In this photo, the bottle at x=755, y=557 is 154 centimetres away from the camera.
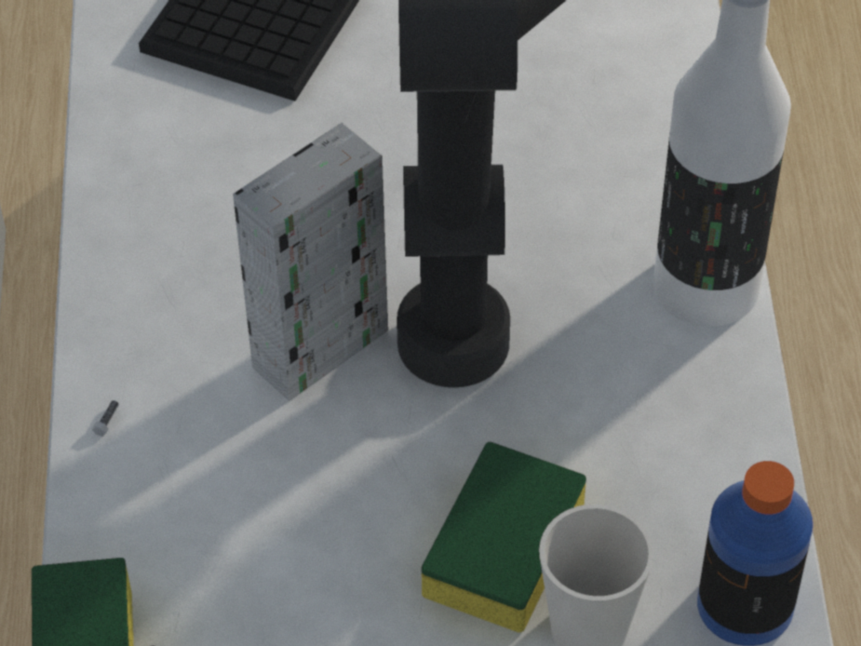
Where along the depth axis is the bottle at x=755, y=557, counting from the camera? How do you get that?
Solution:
Depth ≈ 154.0 cm, as given
So the depth is 154.0 cm.
